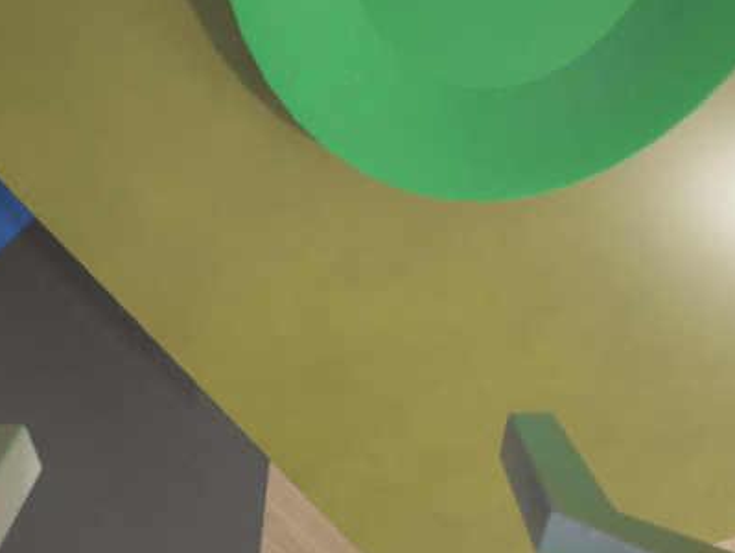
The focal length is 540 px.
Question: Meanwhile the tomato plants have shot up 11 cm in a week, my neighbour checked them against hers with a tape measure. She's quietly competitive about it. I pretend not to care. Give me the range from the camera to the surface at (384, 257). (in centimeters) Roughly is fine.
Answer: Close to 32 cm.

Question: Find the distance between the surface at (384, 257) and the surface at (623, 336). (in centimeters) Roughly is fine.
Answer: 17 cm or so.

